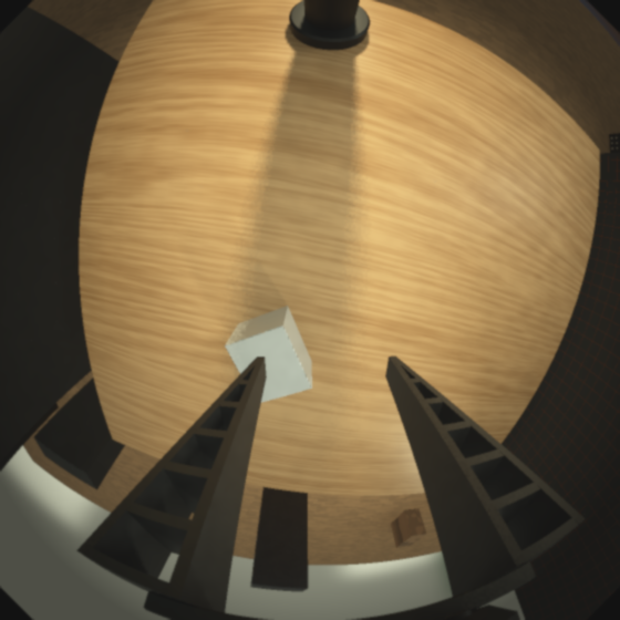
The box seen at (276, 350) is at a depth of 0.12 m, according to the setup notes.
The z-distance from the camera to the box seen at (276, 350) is 0.12 m.
